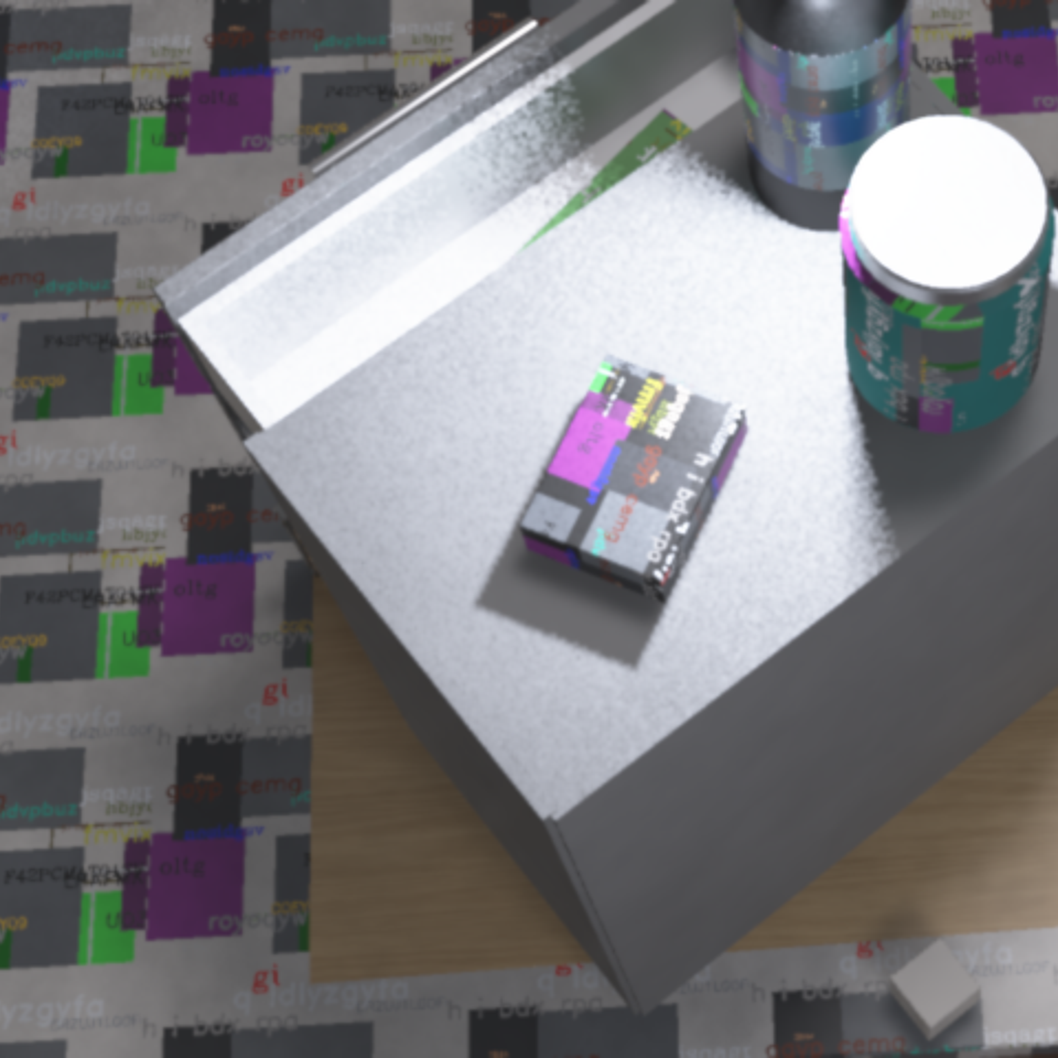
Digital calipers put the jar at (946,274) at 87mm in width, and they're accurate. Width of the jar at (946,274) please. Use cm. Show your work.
Real size = 8.7 cm (from the question)
There's nothing to calculate: the width is 8.7 cm.
